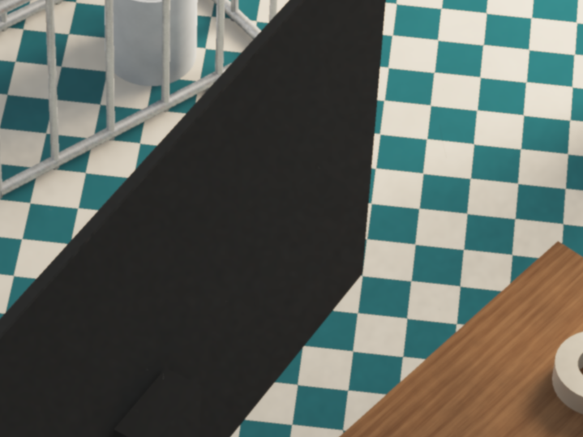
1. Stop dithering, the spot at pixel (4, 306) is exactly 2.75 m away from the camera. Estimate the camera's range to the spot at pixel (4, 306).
The answer is 2.75 m.
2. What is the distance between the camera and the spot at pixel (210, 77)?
Depth: 2.94 m.
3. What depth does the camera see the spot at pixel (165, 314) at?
That's 2.21 m.
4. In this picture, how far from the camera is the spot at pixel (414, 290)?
The camera is 2.78 m from the spot at pixel (414, 290).
